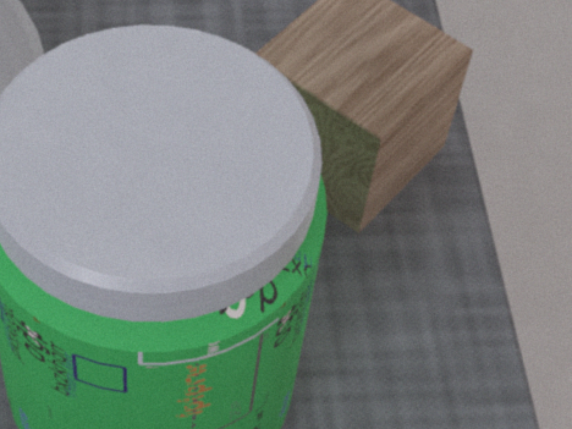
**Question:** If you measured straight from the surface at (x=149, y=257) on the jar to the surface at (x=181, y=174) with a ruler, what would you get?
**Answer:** 2.2 centimetres

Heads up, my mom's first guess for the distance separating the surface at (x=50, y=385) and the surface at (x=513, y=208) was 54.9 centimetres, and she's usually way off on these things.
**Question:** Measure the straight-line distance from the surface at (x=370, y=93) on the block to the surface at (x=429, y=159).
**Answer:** 5.4 centimetres

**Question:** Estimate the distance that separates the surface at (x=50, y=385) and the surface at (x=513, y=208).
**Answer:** 95.5 centimetres

